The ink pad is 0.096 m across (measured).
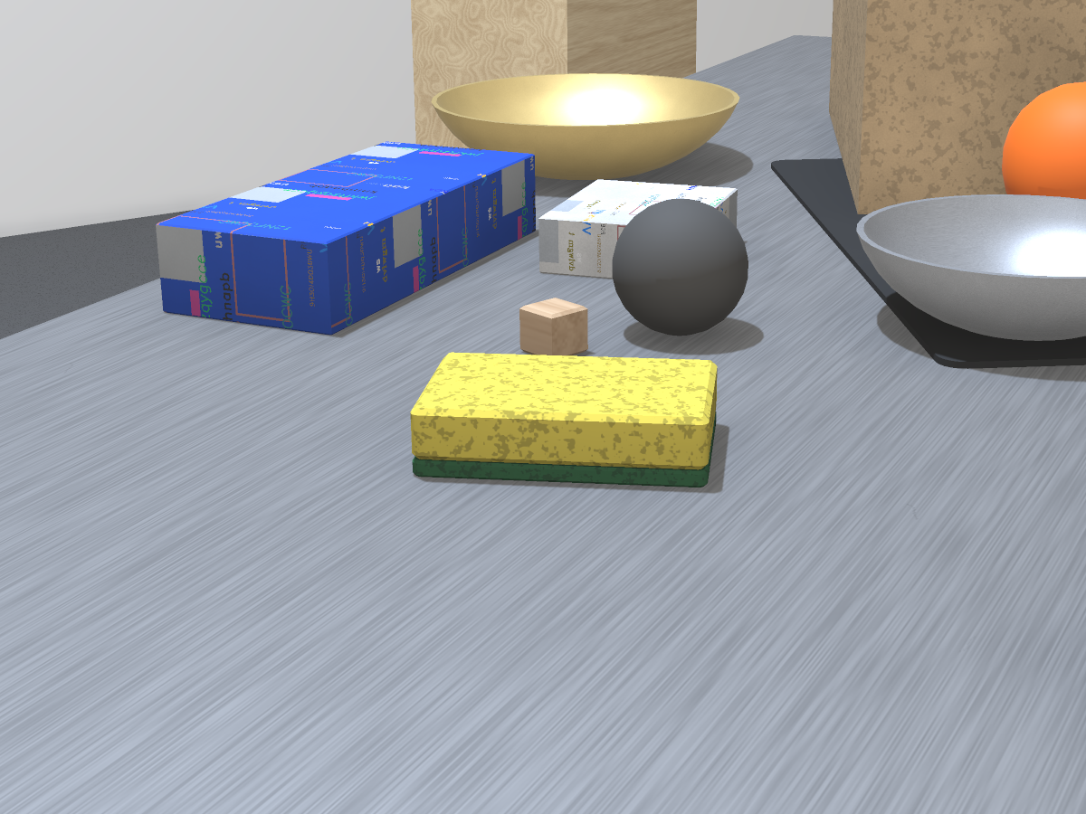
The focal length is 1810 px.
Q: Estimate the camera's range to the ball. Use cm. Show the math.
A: Physical span ~ 5.5 cm
Edges: (612, 267), (747, 267)
Span in the image = 747 - 612 = 135 px
Distance from the camera = focal length * physical span / span in the image = 1810 * 5.5 / 135 = 73.7 cm
